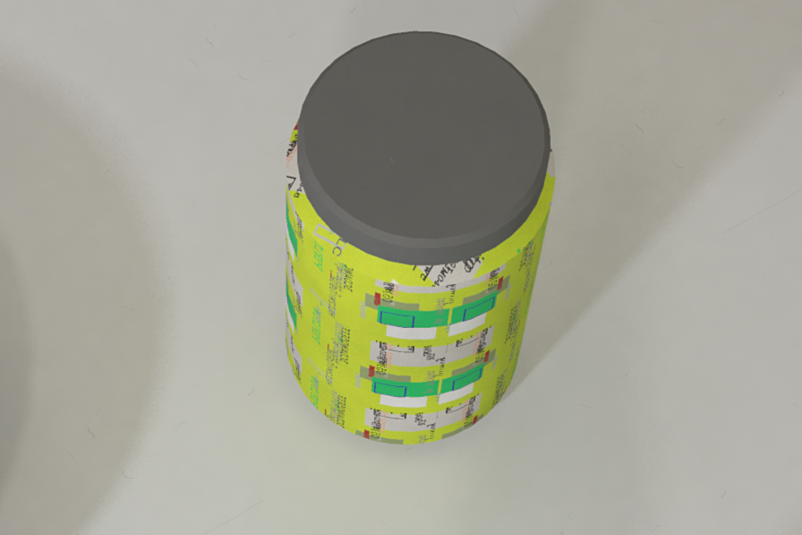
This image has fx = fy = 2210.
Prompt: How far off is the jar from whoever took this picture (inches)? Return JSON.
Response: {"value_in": 25.3}

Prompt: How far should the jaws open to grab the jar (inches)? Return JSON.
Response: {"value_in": 3.2}

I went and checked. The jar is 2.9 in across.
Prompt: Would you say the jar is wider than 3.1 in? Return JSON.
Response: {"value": false}

